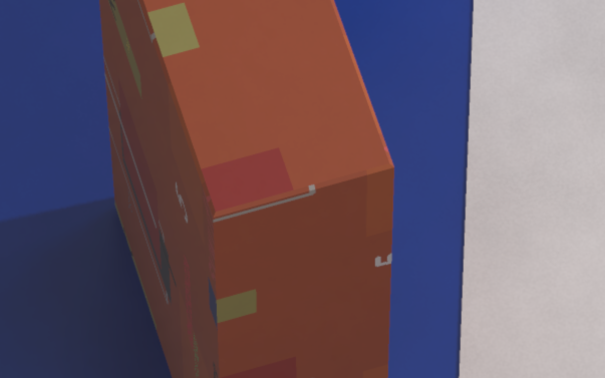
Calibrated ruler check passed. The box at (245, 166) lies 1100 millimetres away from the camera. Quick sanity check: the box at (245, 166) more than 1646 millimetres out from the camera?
no
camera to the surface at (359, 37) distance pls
1319 millimetres
